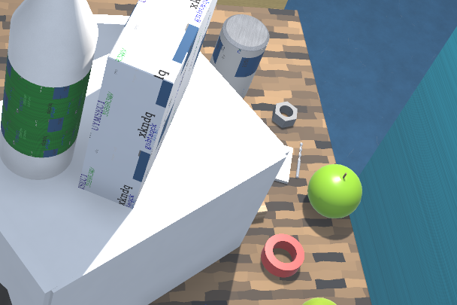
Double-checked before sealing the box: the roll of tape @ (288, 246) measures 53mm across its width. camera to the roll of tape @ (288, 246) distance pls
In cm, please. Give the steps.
Actual size = 5.3 cm (your figure)
Opposite edges: (264, 246), (301, 265)
Size in pixels = √((301 - 264)² + (265 - 246)²) = 42 px
Focal length ≈ 920 px
Distance from the camera = focal length · actual size / size in pixels = 920 · 5.3 / 42 = 116.1 cm
